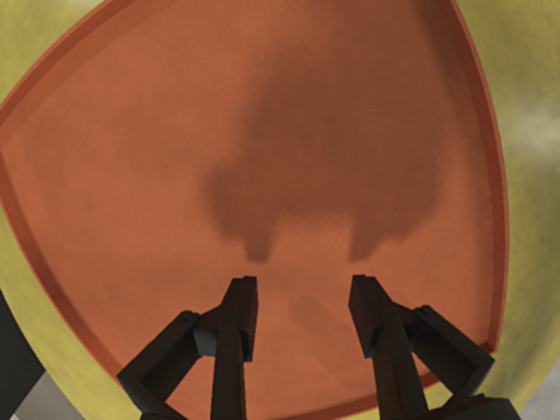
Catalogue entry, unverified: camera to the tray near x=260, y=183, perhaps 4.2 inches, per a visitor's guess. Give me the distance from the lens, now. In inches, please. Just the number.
4.9

